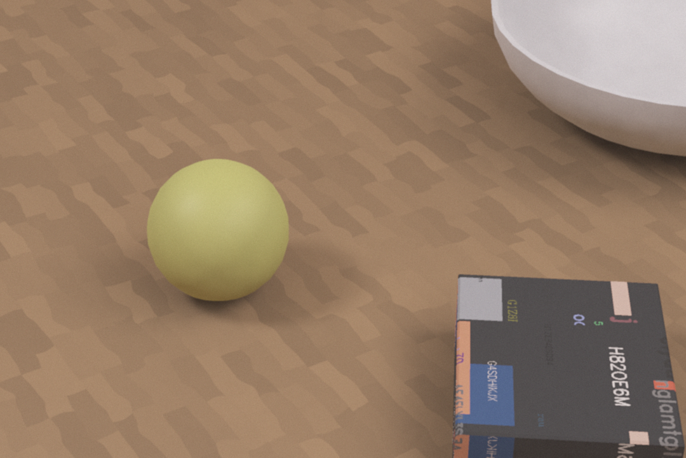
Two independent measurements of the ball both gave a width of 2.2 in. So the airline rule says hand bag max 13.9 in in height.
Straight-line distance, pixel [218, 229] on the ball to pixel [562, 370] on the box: 5.6 in.
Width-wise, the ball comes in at 2.2 in.
